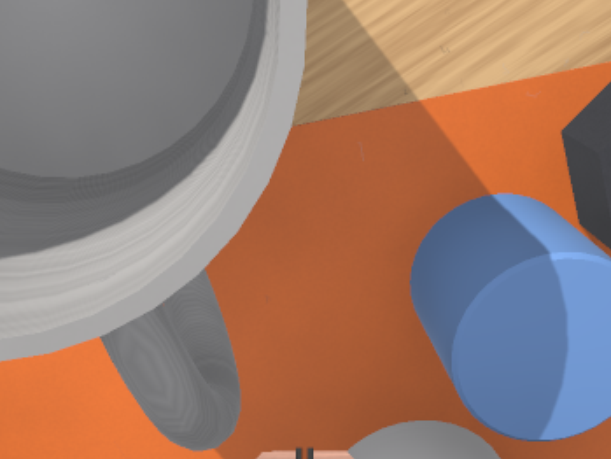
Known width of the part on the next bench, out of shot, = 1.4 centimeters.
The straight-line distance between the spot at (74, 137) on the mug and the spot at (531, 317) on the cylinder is 9.5 centimeters.
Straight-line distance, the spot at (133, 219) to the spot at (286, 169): 5.3 centimeters.
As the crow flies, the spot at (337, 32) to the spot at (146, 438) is 10.2 centimeters.
